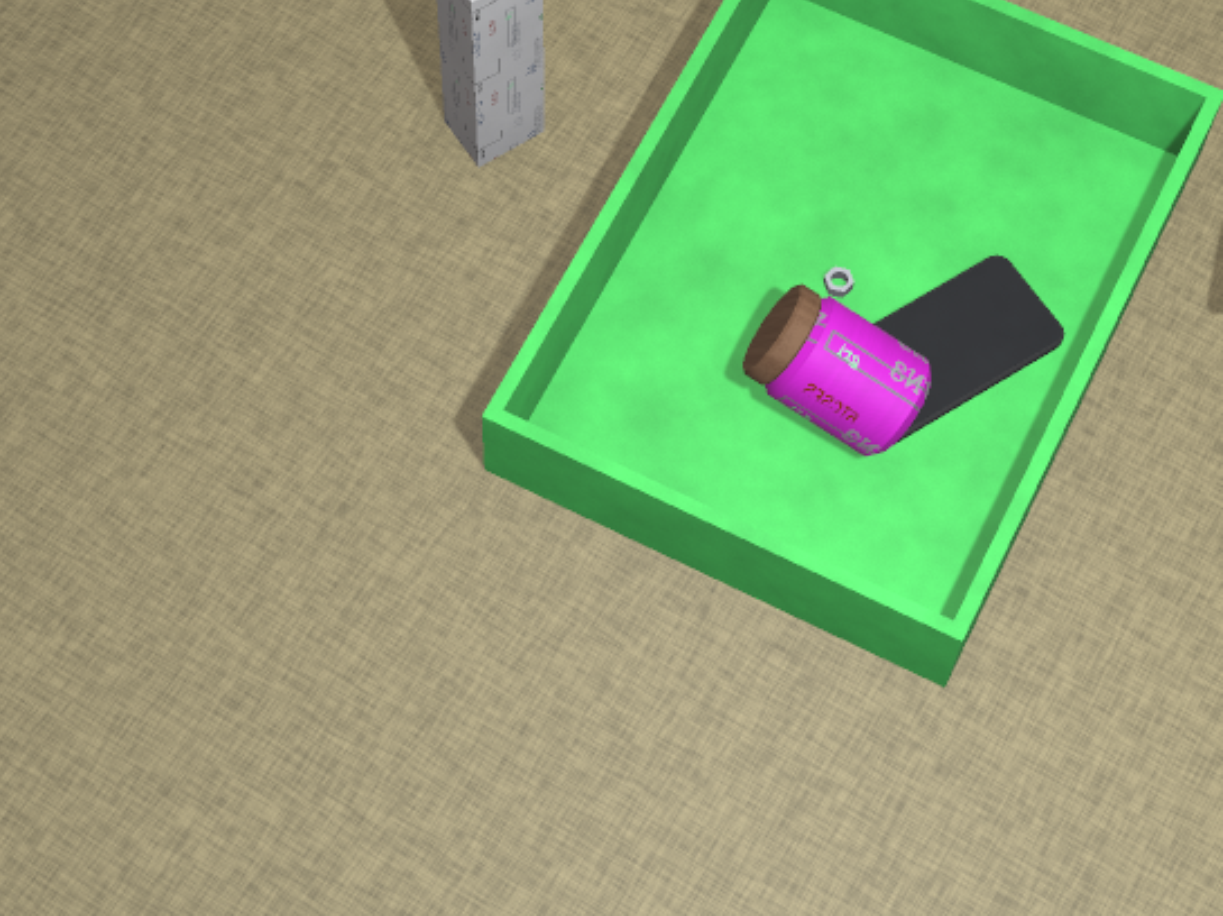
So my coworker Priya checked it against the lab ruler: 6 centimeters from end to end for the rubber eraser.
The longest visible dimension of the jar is 10 centimeters.
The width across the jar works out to 7 centimeters.
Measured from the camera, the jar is 159 centimeters away.
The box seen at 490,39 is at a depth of 163 centimeters.
